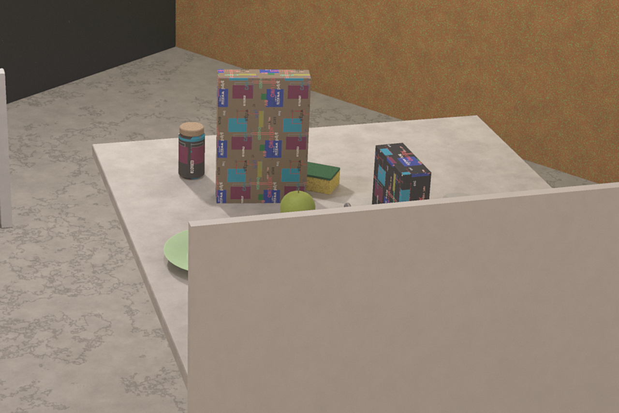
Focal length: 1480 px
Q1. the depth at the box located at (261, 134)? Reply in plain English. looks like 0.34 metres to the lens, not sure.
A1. The depth of the box located at (261, 134) is 3.25 metres.

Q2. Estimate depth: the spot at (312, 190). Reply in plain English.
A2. The depth of the spot at (312, 190) is 3.39 metres.

